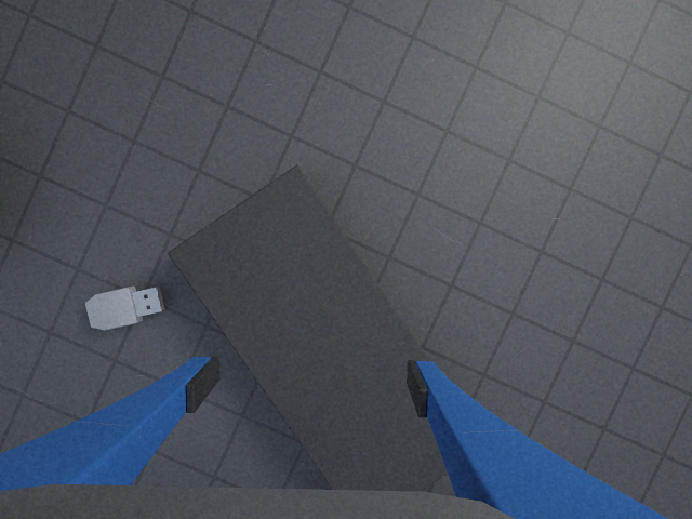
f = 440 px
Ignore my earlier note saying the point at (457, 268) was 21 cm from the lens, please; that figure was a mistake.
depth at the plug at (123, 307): 20.7 cm
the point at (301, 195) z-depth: 19.4 cm
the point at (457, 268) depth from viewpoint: 21.8 cm
